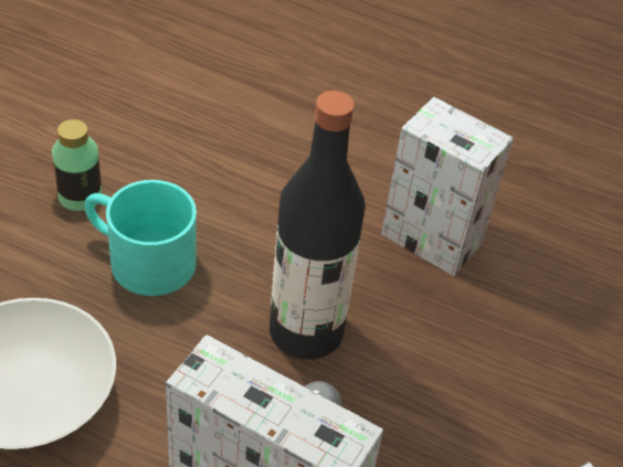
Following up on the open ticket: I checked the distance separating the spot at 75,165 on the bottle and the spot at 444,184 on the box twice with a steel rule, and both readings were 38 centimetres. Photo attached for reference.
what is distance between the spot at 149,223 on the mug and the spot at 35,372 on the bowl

20.6 centimetres.

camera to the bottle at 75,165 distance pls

109.8 centimetres.

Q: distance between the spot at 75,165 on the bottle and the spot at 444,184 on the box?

38 centimetres.

